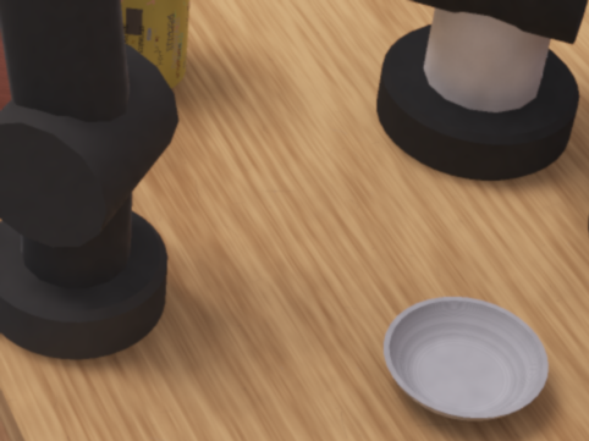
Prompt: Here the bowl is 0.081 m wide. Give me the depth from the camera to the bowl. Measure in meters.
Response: 0.866 m

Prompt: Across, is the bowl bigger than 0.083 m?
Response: no

